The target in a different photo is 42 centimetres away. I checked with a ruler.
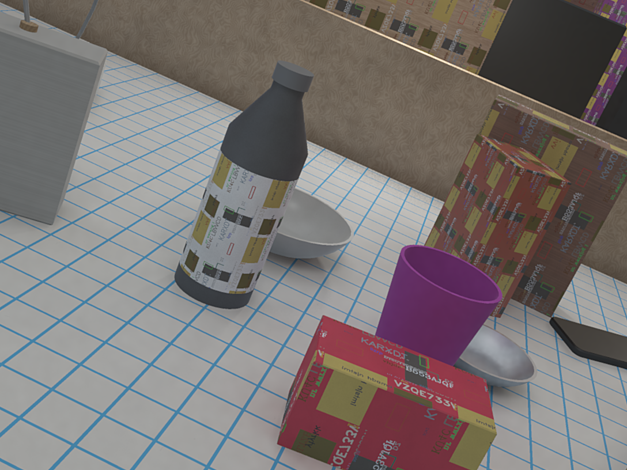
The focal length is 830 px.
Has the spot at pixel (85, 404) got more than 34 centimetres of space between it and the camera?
yes
